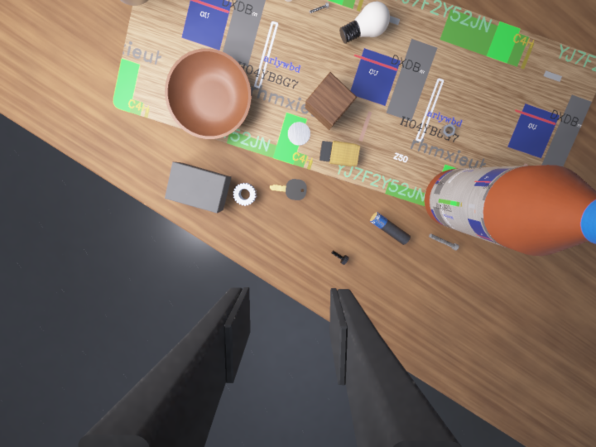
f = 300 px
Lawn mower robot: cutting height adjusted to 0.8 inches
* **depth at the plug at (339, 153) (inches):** 13.4
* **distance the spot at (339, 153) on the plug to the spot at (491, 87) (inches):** 7.4
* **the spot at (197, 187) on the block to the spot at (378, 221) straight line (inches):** 8.2
